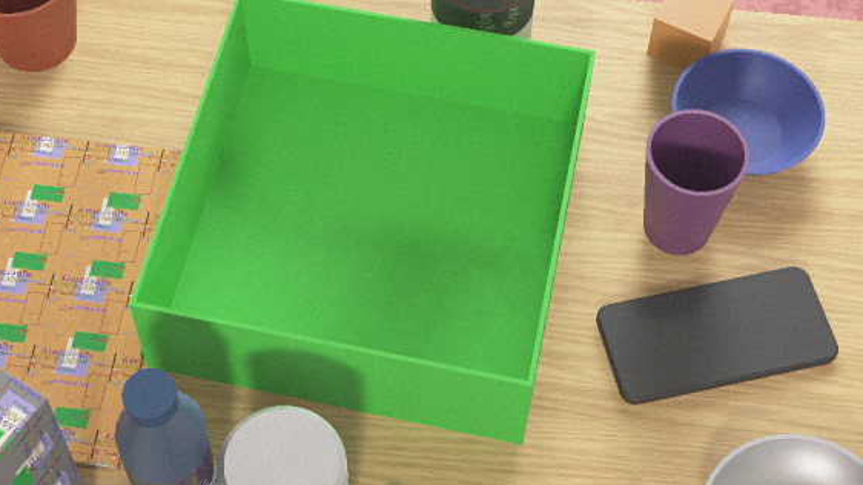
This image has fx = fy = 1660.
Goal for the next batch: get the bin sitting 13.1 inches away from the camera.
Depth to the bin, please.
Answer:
45.6 inches
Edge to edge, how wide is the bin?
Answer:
10.6 inches
